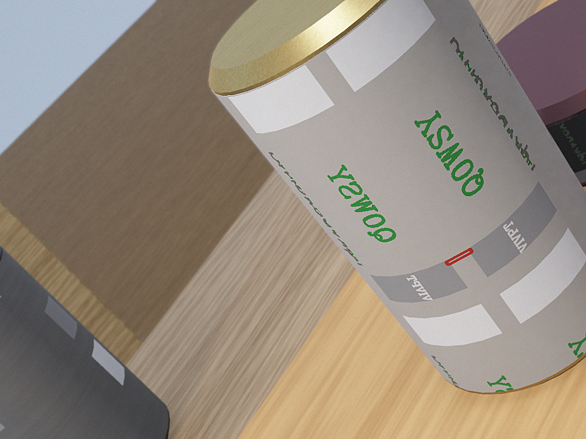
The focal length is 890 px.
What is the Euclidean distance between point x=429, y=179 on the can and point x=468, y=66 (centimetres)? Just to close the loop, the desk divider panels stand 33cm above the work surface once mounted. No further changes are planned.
2.8cm.
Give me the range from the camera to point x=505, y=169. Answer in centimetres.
21.6cm.
